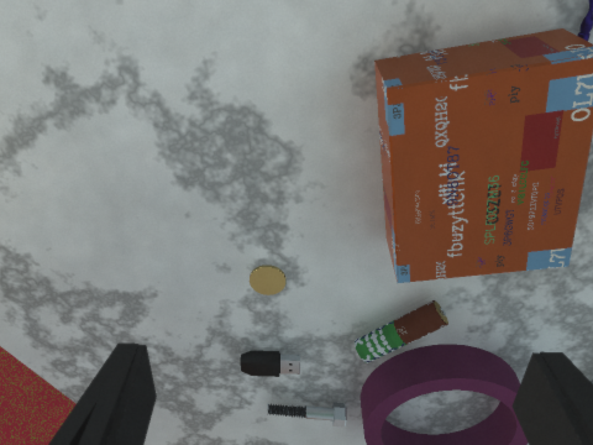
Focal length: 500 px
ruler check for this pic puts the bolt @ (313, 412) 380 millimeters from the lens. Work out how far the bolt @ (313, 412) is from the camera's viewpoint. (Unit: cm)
38 cm
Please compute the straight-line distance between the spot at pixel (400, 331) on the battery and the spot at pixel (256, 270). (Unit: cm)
10.1 cm
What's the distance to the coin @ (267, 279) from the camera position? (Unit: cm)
31.8 cm
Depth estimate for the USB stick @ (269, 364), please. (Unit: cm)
34.9 cm
